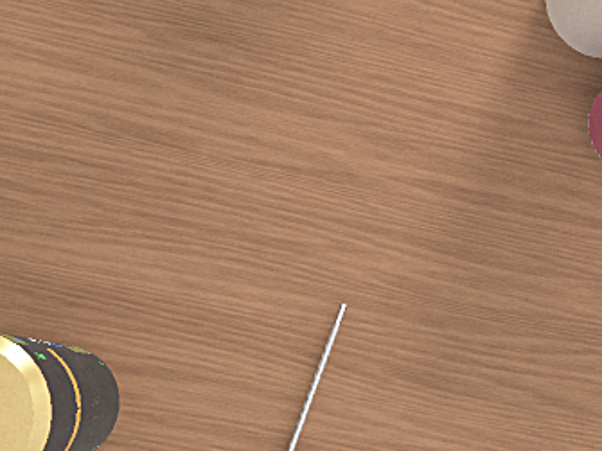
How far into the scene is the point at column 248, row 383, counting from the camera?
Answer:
15 inches.
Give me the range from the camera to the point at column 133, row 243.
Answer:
15 inches.
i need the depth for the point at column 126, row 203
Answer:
15 inches.
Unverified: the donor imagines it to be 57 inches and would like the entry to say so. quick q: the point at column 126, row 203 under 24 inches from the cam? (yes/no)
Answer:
Yes.
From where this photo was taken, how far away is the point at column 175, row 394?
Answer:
15 inches.
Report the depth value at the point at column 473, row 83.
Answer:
16 inches.
